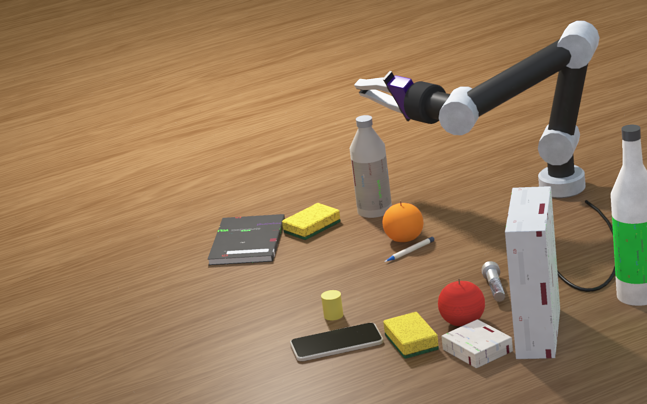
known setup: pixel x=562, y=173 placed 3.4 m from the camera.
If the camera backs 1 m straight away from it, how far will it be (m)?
4.4 m
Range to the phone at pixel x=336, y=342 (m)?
~3 m
